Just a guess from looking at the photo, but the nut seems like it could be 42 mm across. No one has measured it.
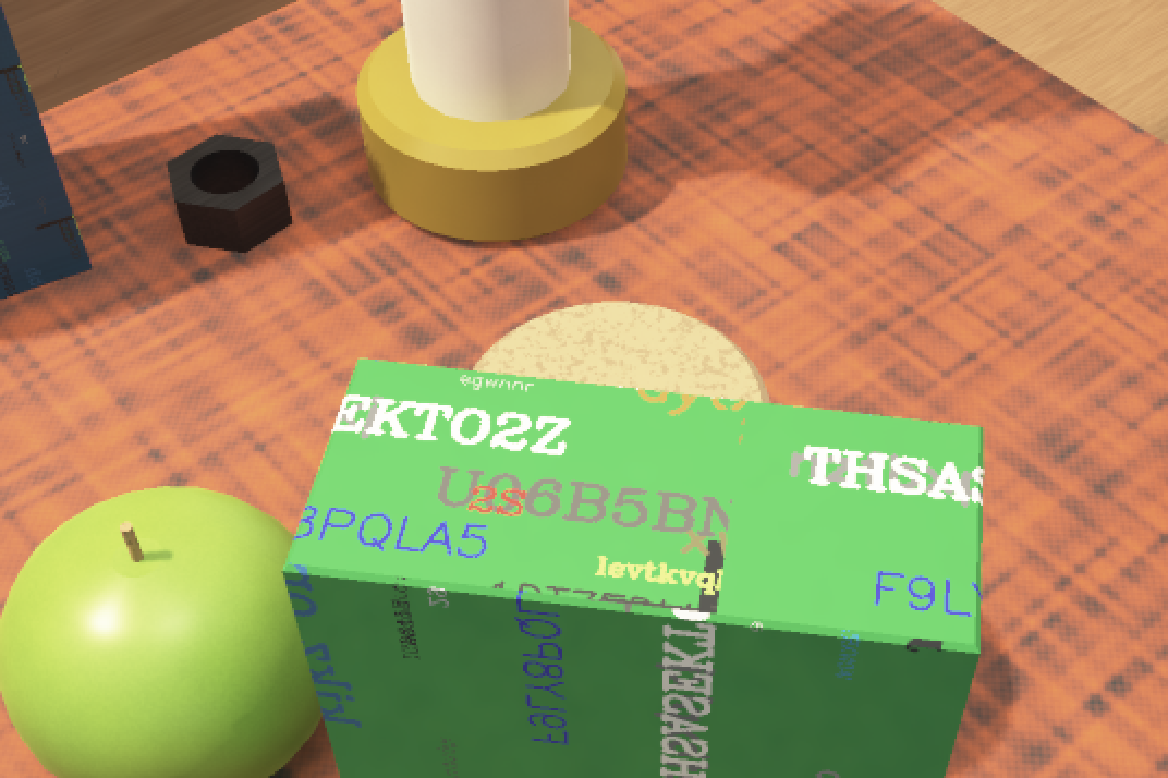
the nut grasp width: 31 mm
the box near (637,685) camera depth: 227 mm
